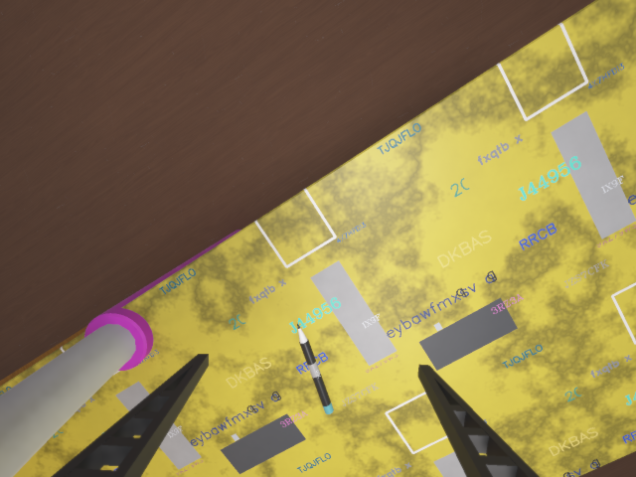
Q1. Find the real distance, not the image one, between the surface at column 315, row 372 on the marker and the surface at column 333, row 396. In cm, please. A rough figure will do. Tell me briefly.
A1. Looks like 6 centimeters.

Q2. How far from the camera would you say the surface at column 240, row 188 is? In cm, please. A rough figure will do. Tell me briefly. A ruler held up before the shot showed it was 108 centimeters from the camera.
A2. Using the given value, 108 centimeters.

